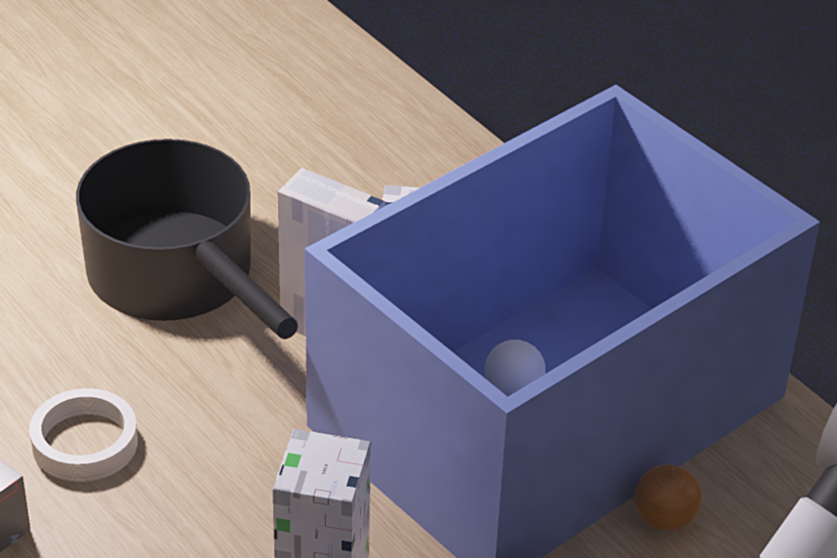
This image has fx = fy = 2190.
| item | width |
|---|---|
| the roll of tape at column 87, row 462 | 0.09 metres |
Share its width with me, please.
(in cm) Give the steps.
Real span ≈ 9.0 cm (given)
Answer: 9.0 cm
